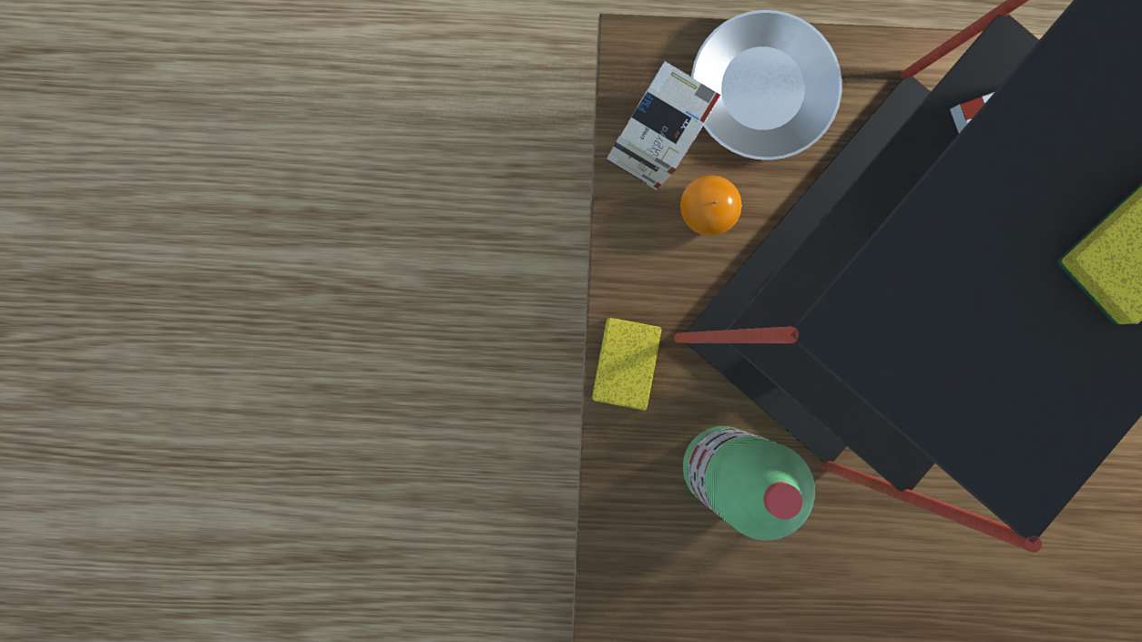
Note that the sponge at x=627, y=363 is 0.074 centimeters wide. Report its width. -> That 0.074 centimeters doesn't fit this picture. I'd estimate 5.8 centimeters.
